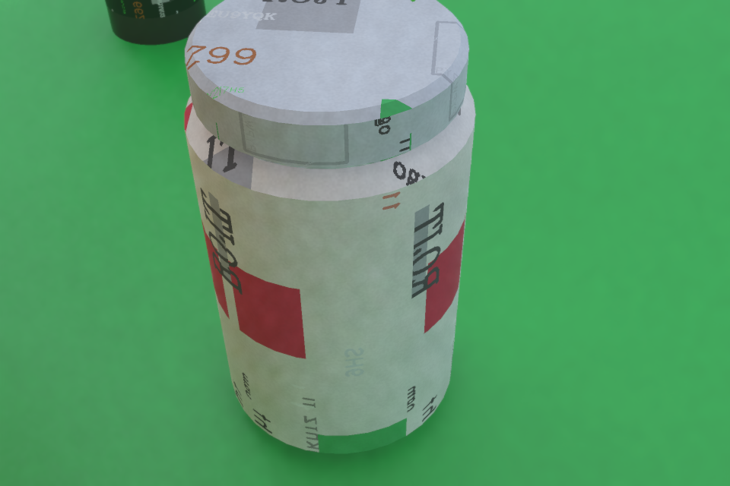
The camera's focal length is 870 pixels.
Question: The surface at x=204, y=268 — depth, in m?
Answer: 0.322

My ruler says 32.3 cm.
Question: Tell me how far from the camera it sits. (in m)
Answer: 0.323

